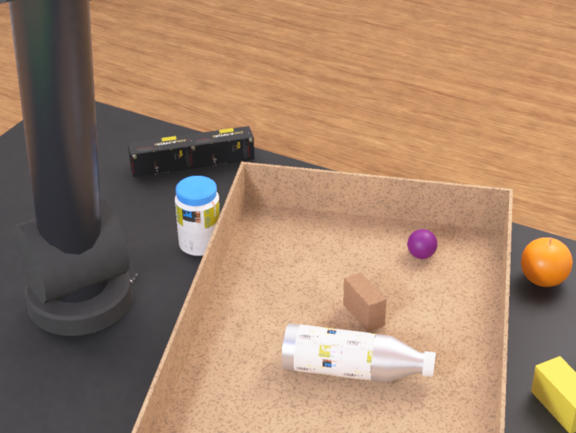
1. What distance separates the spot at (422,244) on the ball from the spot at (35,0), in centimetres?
Around 65.8cm, point to point.
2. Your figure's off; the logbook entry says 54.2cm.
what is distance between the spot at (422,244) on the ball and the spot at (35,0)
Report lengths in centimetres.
The answer is 54.2cm.
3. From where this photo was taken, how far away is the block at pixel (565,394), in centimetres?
101.4cm from the camera.
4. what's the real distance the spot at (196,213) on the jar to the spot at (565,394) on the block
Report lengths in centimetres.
45.3cm
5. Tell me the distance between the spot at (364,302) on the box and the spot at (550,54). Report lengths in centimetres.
211.1cm
